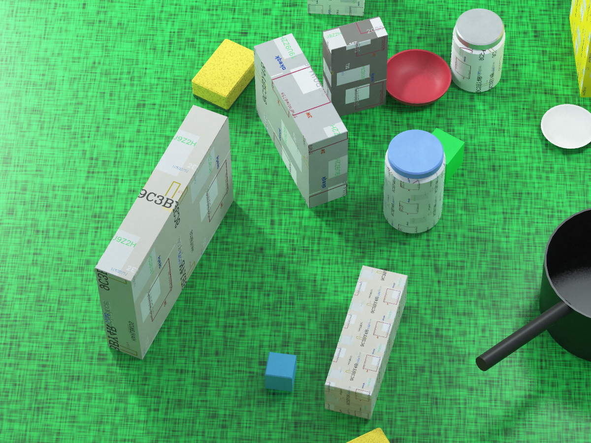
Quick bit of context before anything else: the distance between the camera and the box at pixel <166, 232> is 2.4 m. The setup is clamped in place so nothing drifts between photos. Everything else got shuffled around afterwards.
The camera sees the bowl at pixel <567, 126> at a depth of 2.67 m.
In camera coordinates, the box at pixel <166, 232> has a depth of 2.4 m.
